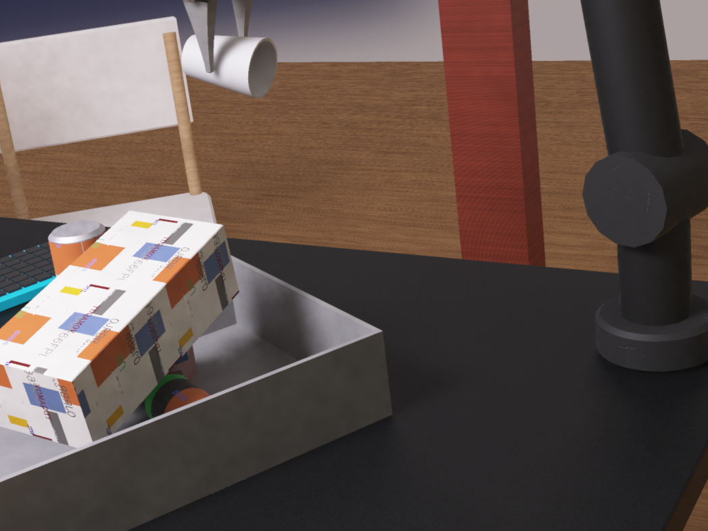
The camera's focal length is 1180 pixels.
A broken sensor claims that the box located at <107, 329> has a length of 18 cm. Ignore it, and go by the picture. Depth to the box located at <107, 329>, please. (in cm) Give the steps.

Physical span ≈ 23.2 cm
Endpoints: (5, 428), (224, 228)
Span in the image = √((224 - 5)² + (428 - 228)²) = 297 px
Depth = focal length · physical span / span in the image = 1180 · 23.2 / 297 = 92.2 cm
